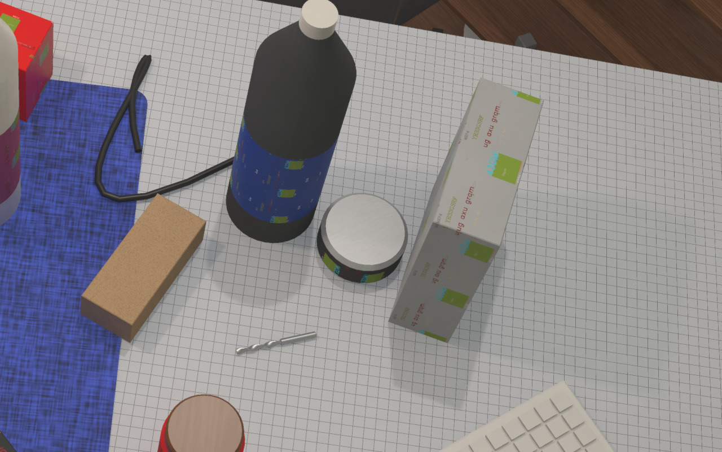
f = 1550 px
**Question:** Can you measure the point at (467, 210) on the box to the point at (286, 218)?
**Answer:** ~0.21 m.

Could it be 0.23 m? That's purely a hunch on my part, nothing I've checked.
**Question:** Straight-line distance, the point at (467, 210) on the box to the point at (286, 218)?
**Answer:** ~0.21 m.

